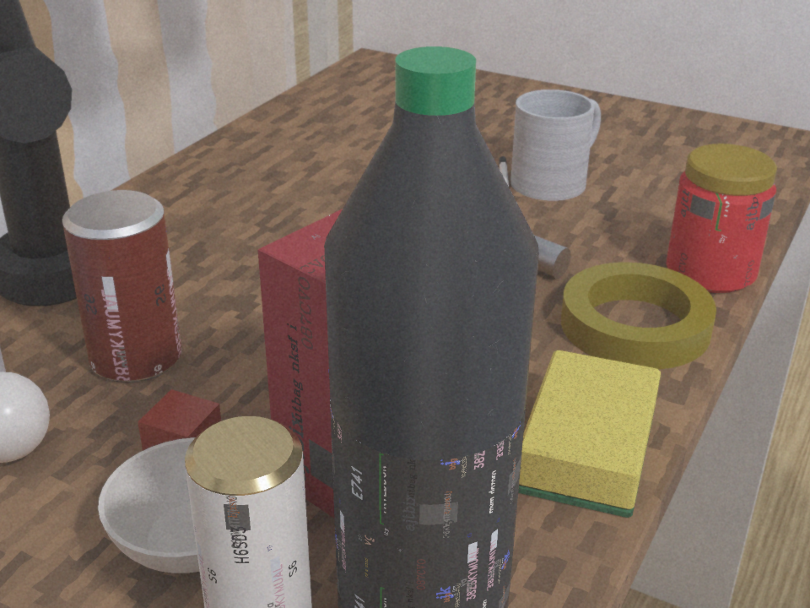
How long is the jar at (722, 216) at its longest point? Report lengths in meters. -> 0.114 meters
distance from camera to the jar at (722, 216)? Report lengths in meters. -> 0.798 meters
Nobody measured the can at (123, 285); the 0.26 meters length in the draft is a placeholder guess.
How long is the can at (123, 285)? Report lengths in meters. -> 0.133 meters
